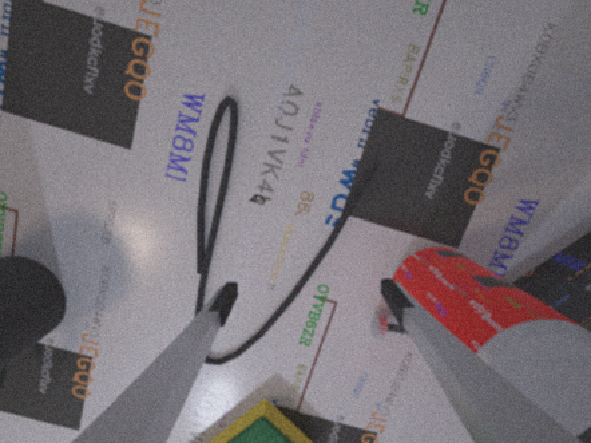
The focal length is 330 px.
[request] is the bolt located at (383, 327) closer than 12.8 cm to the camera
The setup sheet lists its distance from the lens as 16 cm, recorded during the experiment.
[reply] No
